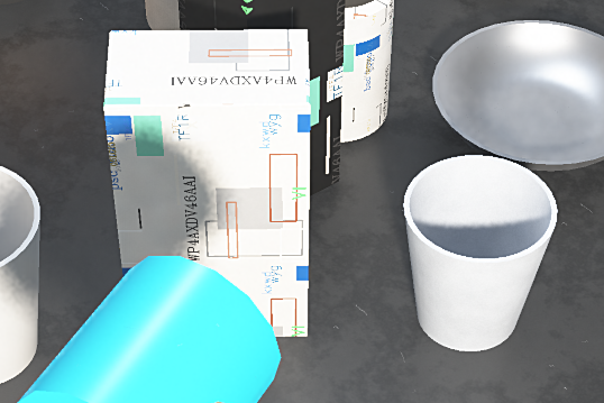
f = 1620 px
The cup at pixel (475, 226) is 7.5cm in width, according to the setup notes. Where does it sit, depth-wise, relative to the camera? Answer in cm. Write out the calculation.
True size = 7.5 cm (from the question)
Edges: (411, 260), (547, 244)
Size in the image = √((547 - 411)² + (260 - 244)²) = 137 px
Distance = focal length × true size / size in the image = 1620 × 7.5 / 137 = 88.7 cm
